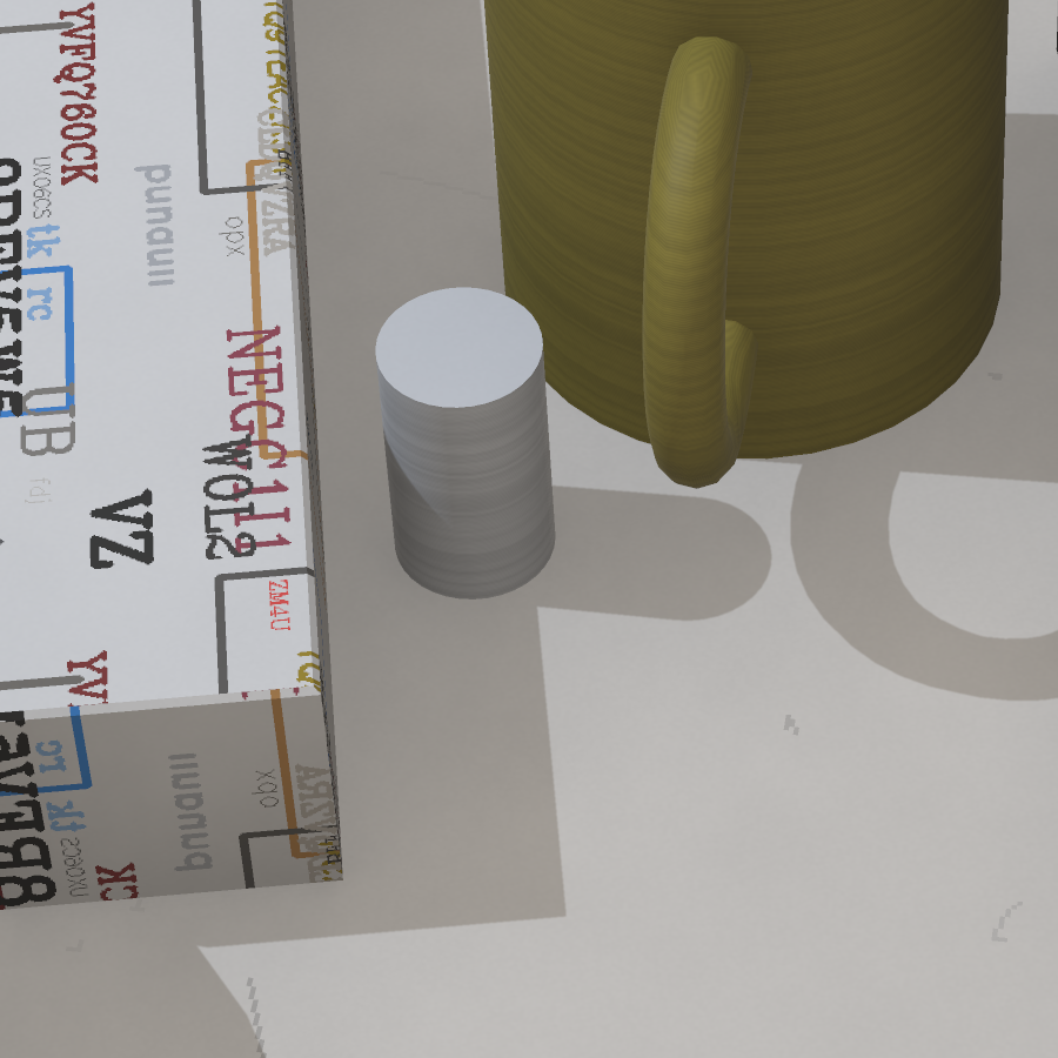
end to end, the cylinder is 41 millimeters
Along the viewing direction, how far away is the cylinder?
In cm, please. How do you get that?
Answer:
Real span = 4.1 cm (as stated)
Opposite edges: (454, 289), (479, 597)
Span in the image = sqrt((479 - 454)^2 + (597 - 289)^2) = 309 px
Focal length: about 5160 px
Distance = focal length * real span / span in the image = 5160 * 4.1 / 309 = 68.5 cm
